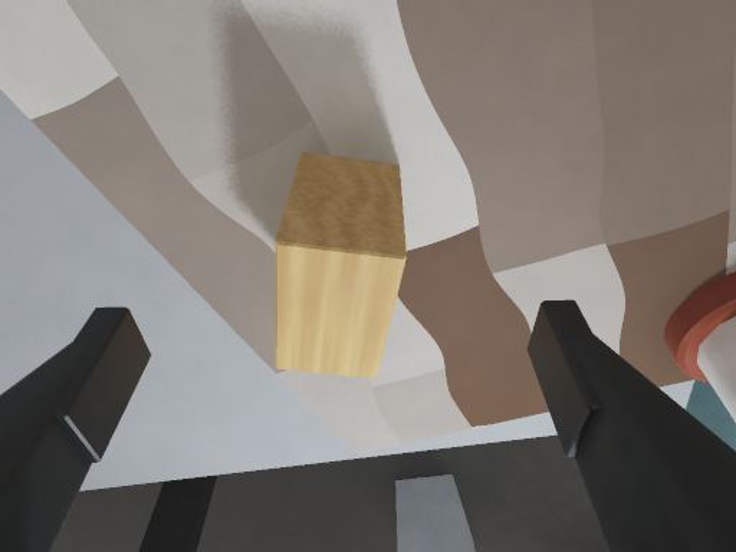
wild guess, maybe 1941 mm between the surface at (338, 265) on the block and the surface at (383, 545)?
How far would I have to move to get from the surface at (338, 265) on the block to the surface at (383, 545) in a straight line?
About 2427 mm apart.
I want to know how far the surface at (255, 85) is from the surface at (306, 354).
Estimated: 120 mm.
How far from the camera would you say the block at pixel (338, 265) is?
It's 167 mm away.
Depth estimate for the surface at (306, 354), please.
I'd say 200 mm.
